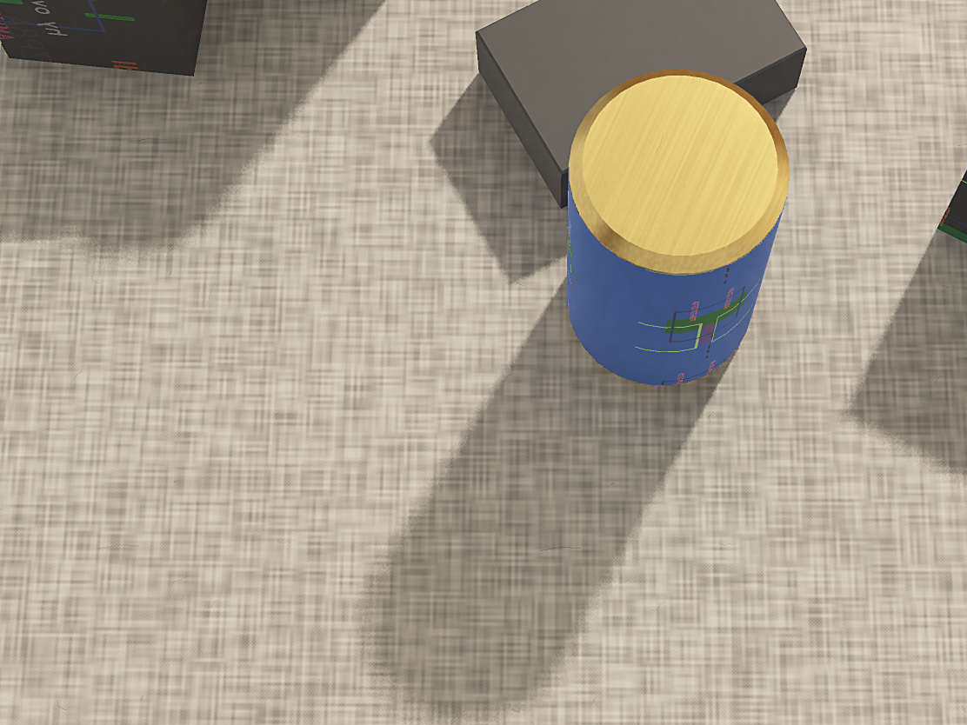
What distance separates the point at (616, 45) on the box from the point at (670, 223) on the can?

13.6 centimetres

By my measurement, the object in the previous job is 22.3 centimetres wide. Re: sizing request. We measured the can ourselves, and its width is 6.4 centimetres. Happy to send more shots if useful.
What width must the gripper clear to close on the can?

6.4 centimetres

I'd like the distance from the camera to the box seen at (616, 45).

68.8 centimetres

